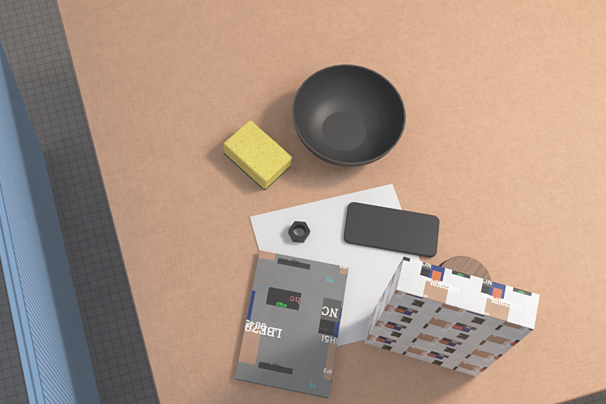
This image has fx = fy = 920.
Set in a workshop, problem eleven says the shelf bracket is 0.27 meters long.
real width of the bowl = 0.2 meters.
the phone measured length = 0.16 meters.
